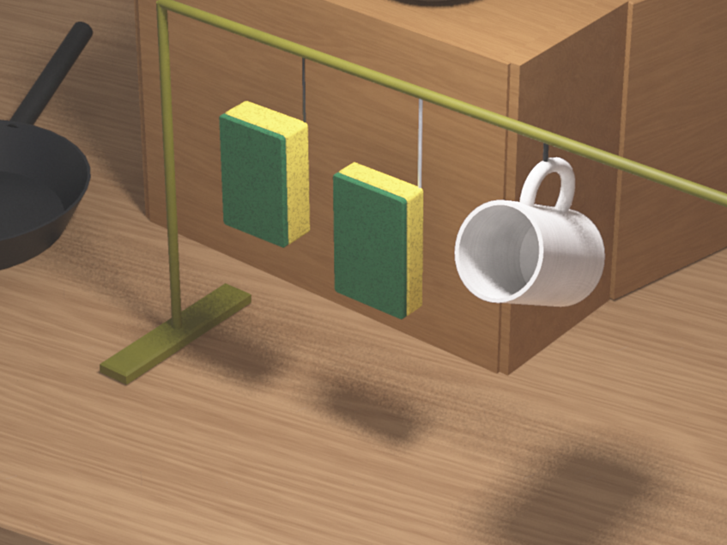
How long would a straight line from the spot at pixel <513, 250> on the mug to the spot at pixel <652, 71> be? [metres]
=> 0.3 m
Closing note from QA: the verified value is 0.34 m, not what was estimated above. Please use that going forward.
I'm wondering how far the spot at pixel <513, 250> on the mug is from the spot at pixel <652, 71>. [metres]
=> 0.34 m
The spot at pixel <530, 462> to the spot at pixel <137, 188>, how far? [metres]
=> 0.63 m
